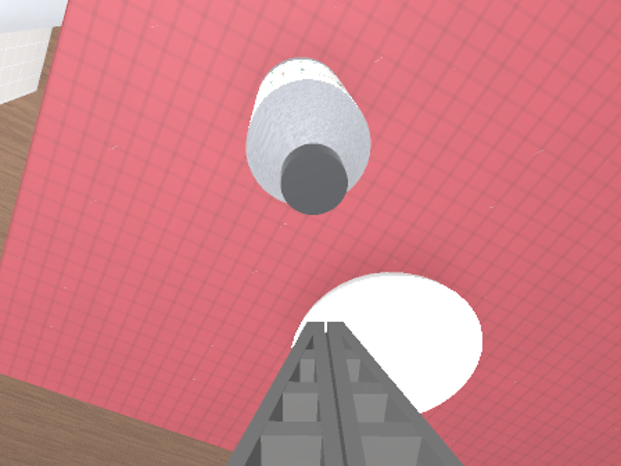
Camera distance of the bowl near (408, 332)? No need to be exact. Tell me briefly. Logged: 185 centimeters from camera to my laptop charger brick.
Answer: Looks like 46 centimeters.
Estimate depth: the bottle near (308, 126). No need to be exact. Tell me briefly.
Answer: Roughly 22 centimeters from the viewpoint.
